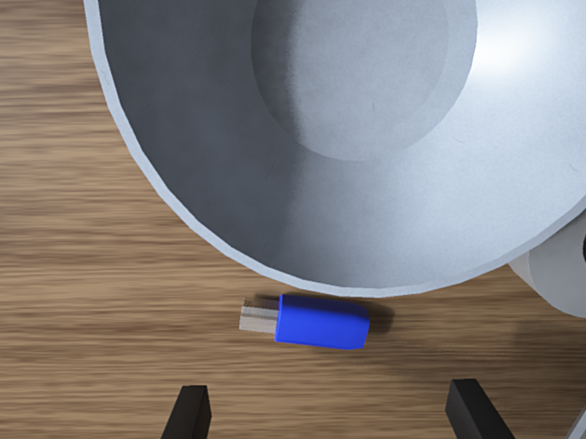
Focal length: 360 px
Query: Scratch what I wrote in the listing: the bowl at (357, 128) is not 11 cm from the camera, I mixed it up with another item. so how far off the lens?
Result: 12.4 cm
